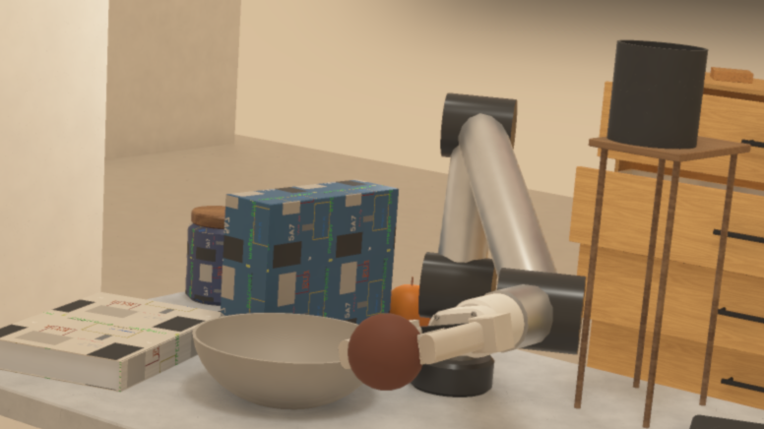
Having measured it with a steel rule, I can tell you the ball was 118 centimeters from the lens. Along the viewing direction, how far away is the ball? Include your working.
Distance: about 118.0 cm, as given
Answer: 118.0 cm
